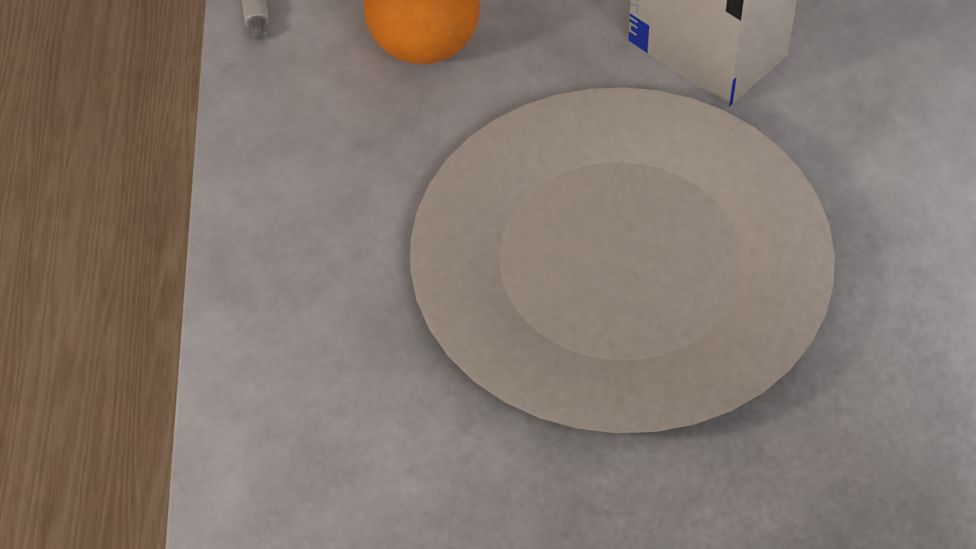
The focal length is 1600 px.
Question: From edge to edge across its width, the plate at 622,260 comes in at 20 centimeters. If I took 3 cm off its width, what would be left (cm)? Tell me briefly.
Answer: That would be 17 cm.

